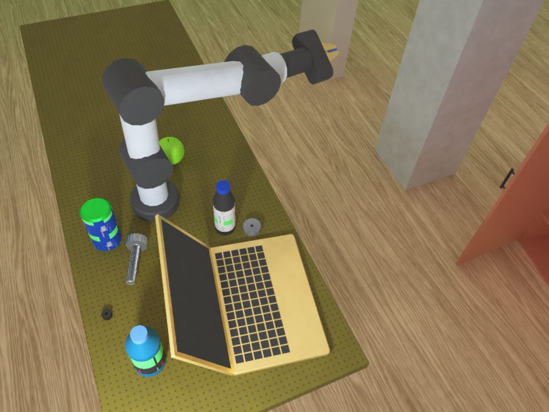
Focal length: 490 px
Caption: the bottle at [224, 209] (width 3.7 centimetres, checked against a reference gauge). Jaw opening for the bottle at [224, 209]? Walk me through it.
True size = 3.7 cm, as given
Answer: 3.7 cm
